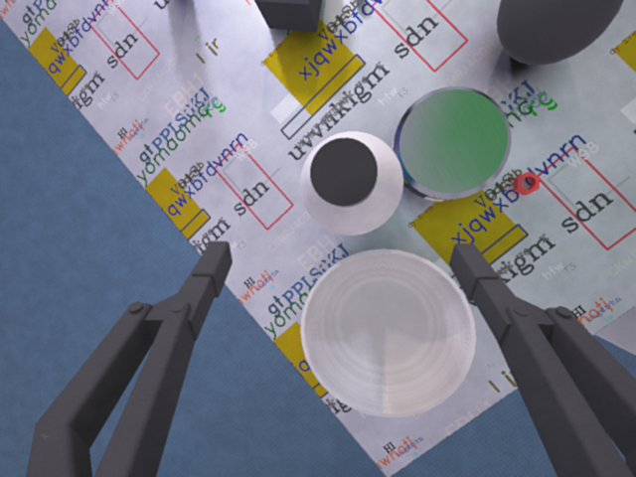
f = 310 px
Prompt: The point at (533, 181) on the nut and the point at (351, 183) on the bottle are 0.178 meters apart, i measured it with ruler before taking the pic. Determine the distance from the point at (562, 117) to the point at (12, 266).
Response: The point at (562, 117) and the point at (12, 266) are 1.668 meters apart.

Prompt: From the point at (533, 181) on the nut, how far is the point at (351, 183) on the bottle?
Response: The Euclidean distance from the point at (533, 181) on the nut to the point at (351, 183) on the bottle measures 0.178 meters.

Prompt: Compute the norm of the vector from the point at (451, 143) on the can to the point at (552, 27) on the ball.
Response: The direct distance between the point at (451, 143) on the can and the point at (552, 27) on the ball works out to 0.078 meters.

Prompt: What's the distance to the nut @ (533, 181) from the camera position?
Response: The range from the camera to the nut @ (533, 181) is 0.226 meters.

